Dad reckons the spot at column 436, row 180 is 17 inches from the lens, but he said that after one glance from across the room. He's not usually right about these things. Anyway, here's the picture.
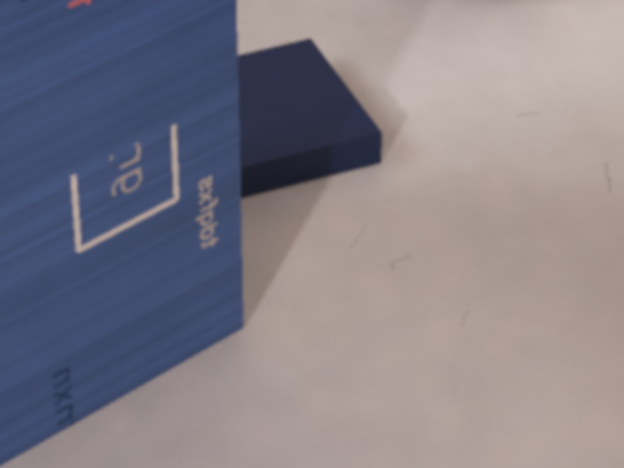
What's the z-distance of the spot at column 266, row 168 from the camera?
It's roughly 23.4 inches from the lens.

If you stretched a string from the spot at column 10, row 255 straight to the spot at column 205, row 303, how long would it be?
Around 2.5 inches, point to point.

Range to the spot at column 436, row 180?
Depth: 23.8 inches.

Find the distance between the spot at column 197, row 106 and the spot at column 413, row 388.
It comes to 3.3 inches.

